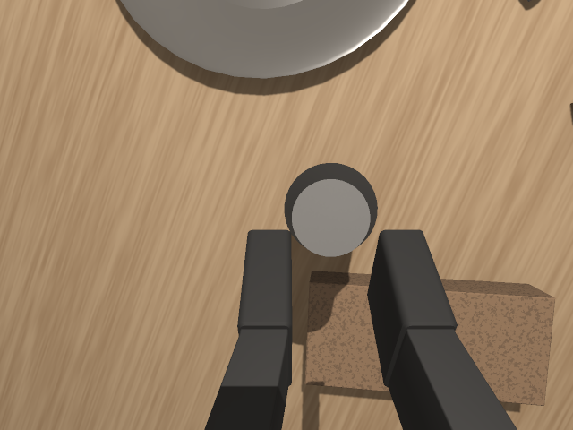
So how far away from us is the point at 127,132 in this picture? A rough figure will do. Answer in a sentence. The depth of the point at 127,132 is 31 cm.
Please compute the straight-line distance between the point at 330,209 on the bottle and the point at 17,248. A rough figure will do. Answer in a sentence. The segment joining the point at 330,209 on the bottle and the point at 17,248 has a length of 30 cm.
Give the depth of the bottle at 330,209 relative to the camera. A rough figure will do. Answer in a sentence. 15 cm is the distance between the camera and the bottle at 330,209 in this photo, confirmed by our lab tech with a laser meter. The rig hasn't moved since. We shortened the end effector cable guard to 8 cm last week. The distance from the camera to the bottle at 330,209 is 15 cm.
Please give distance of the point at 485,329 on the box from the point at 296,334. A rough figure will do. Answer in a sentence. The vector from the point at 485,329 on the box to the point at 296,334 has a length of 13 cm.
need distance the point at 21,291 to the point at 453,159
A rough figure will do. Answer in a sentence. The Euclidean distance from the point at 21,291 to the point at 453,159 measures 35 cm.
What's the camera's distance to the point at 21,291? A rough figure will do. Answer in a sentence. The camera is separated from the point at 21,291 by 32 cm.
